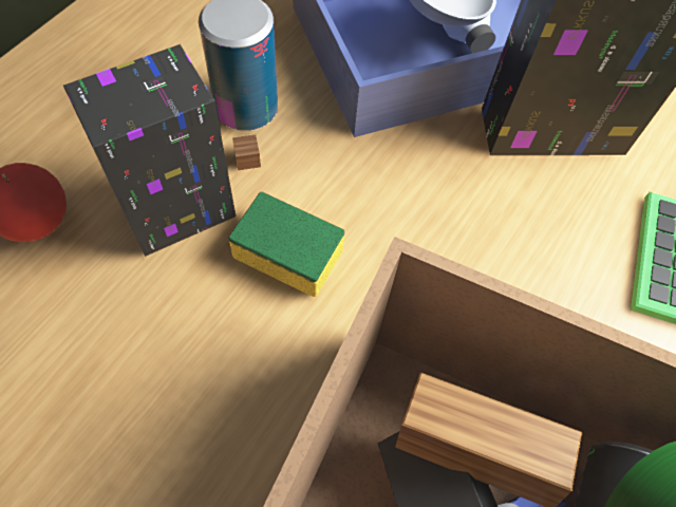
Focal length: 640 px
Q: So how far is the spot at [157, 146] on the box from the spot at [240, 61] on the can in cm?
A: It's about 13.9 cm.
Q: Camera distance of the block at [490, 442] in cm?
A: Around 39.8 cm.
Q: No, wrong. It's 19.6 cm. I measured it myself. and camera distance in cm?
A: Using the given value, 19.6 cm.
